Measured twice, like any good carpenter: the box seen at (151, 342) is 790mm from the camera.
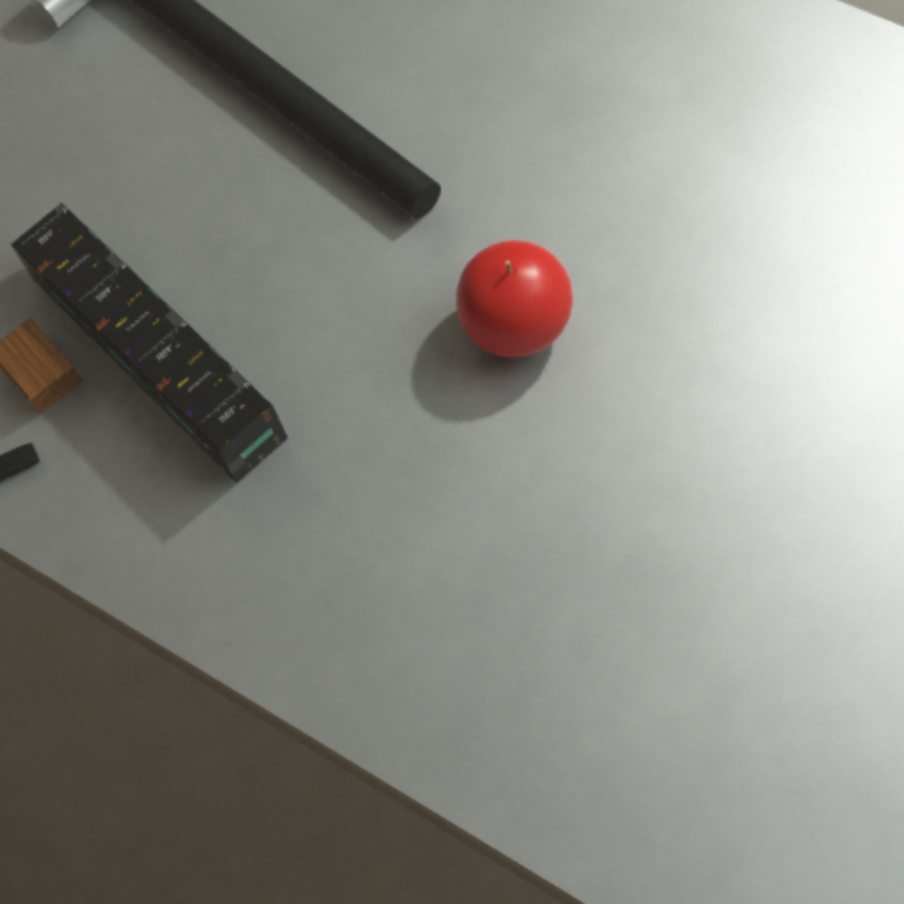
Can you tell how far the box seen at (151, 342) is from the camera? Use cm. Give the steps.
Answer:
Depth = 79.0 cm, as given
So the depth is 79.0 cm.
